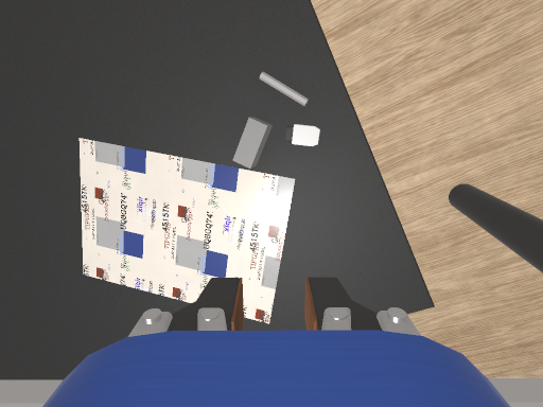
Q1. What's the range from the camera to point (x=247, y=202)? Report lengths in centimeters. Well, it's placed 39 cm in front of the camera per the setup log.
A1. 39cm

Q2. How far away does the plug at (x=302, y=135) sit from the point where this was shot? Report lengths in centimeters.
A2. roughly 34.4cm

